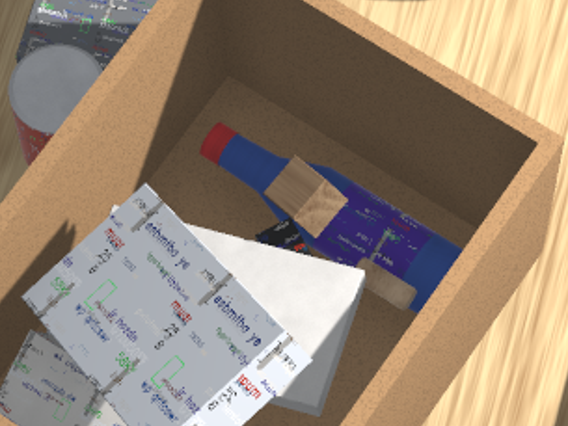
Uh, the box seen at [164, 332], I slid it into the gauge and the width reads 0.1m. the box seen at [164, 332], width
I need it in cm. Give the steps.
Physical span: about 10.0 cm (given)
No estimate is needed, so the answer is 10.0 cm.
